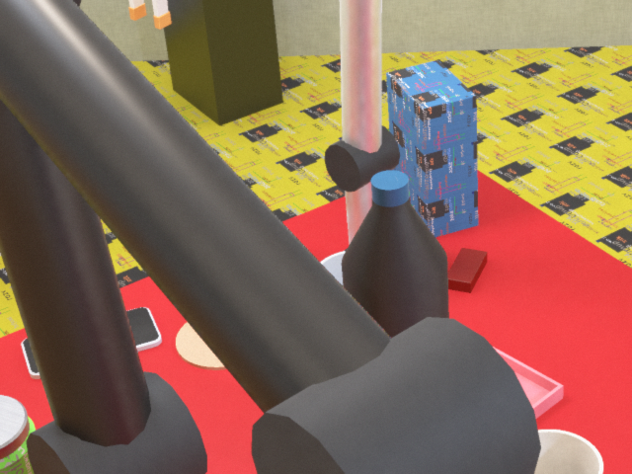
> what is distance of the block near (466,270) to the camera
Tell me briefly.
Approximately 1.467 metres.
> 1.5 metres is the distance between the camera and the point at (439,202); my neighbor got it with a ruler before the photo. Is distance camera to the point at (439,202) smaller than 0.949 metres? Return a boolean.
False
